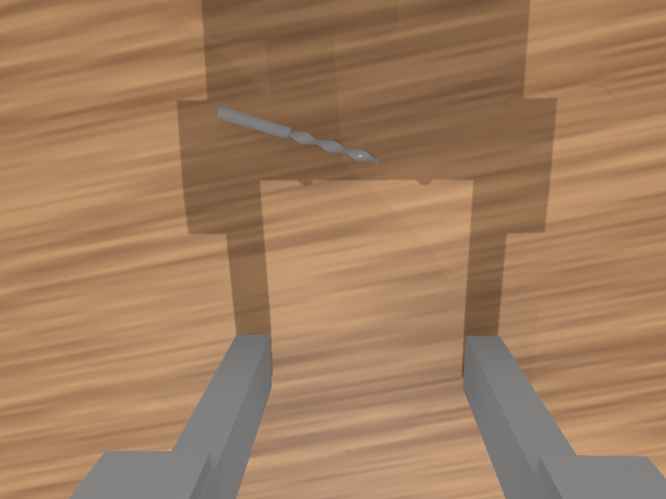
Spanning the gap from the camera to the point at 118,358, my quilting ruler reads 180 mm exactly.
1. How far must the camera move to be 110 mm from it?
That would be 70 mm.
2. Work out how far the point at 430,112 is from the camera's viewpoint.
The depth is 158 mm.
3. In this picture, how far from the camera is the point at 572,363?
Depth: 174 mm.
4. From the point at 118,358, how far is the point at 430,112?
I get 129 mm.
